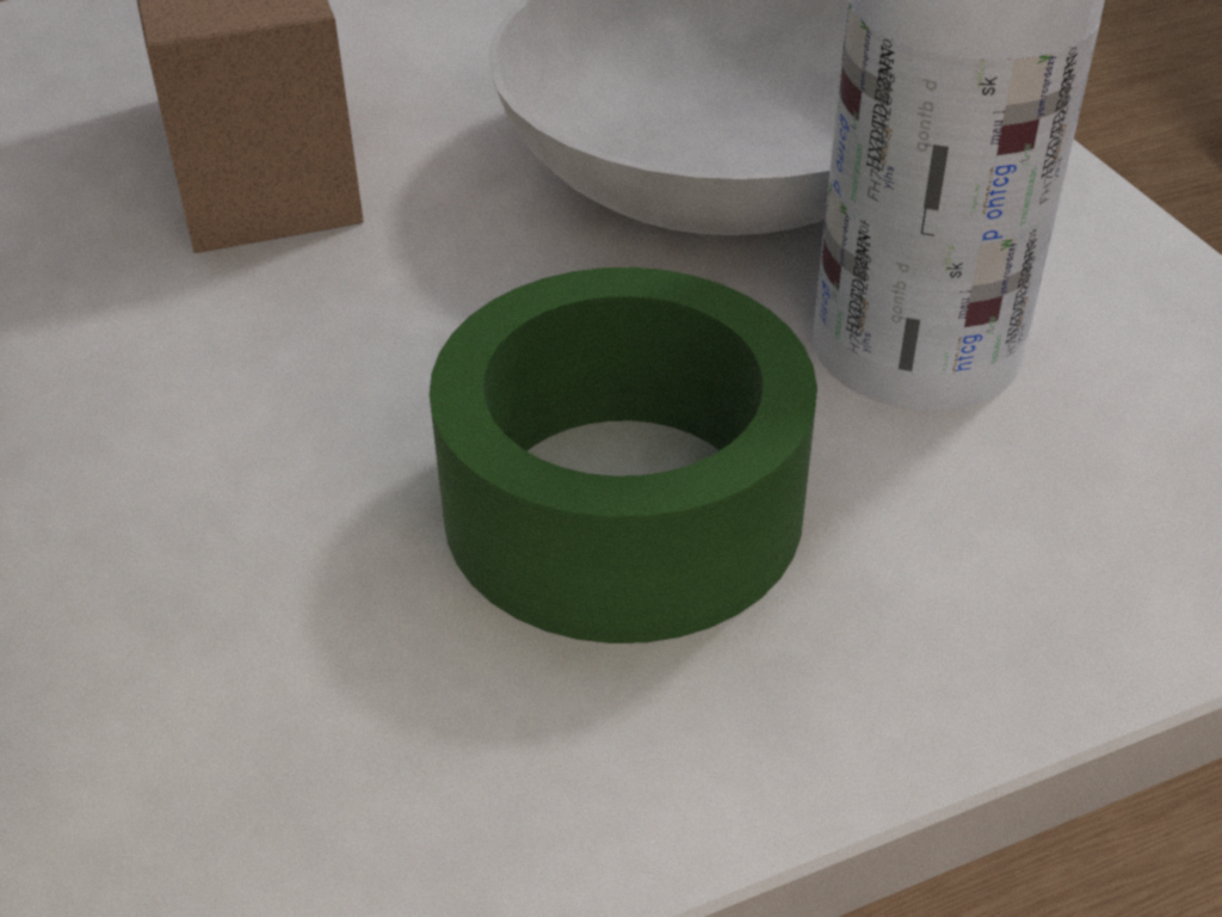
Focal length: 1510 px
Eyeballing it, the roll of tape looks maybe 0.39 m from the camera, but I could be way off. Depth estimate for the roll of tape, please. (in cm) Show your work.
Physical span ≈ 9.9 cm
Edge pixels: (436, 455), (809, 455)
Span in the image = 809 − 436 = 373 px
Distance from the camera = focal length × physical span / span in the image = 1510 × 9.9 / 373 = 40.1 cm
